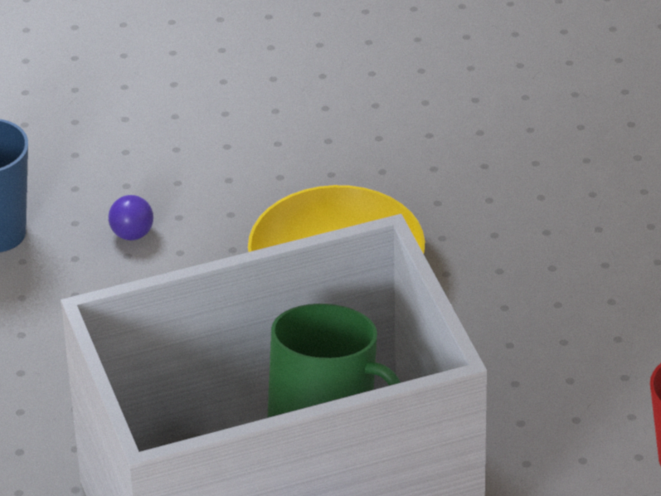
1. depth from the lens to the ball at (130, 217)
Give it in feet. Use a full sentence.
The camera is separated from the ball at (130, 217) by 10 ft.
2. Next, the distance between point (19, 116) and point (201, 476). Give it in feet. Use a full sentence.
The segment joining point (19, 116) and point (201, 476) has a length of 2.4 ft.
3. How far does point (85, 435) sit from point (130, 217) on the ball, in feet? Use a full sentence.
As the crow flies, point (130, 217) on the ball to point (85, 435) is 1.1 ft.
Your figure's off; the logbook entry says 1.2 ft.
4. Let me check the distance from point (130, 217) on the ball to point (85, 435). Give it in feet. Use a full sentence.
The distance from point (130, 217) on the ball to point (85, 435) is 1.2 ft.
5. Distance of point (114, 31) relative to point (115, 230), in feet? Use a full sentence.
In the real scene, point (115, 230) and point (114, 31) are separated by 1.1 ft, point to point.
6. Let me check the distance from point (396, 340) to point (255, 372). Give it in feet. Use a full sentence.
The straight-line distance between point (396, 340) and point (255, 372) is 0.4 ft.
